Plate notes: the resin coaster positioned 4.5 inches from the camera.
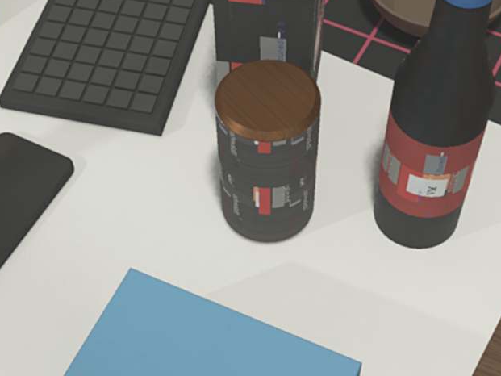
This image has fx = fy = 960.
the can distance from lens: 22.7 inches
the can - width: 2.5 inches
